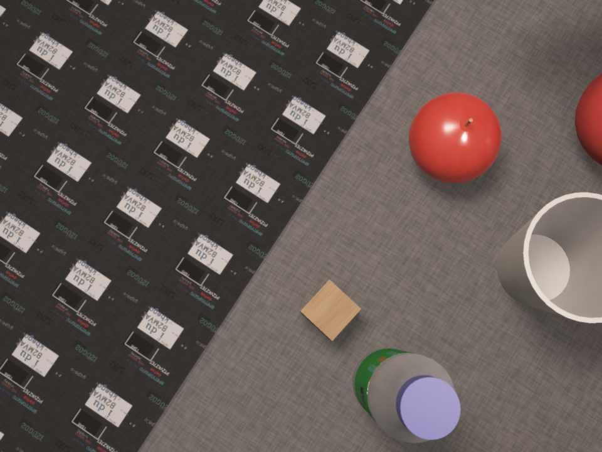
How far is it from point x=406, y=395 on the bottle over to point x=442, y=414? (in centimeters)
2cm
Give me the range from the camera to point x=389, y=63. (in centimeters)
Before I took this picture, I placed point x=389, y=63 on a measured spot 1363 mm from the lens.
136.3cm
